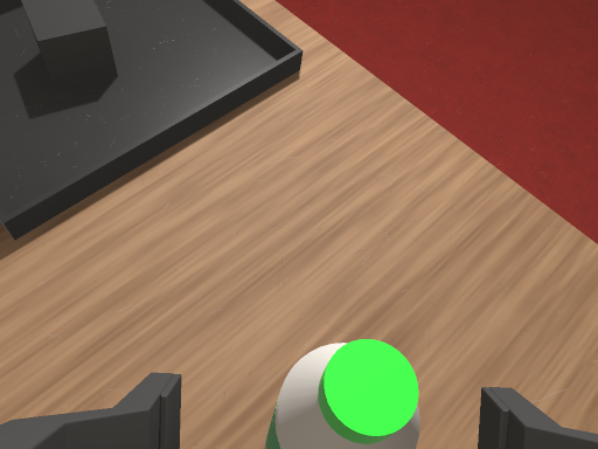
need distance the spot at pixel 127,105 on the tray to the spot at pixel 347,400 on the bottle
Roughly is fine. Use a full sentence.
As the crow flies, the spot at pixel 127,105 on the tray to the spot at pixel 347,400 on the bottle is 28 centimetres.

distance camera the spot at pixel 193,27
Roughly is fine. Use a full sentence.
The distance from the camera to the spot at pixel 193,27 is 42 centimetres.

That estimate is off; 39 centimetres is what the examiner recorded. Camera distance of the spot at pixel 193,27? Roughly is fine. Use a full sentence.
The range from the camera to the spot at pixel 193,27 is 39 centimetres.

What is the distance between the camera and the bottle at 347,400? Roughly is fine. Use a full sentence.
Seen from the camera, the bottle at 347,400 lies at a depth of 15 centimetres.

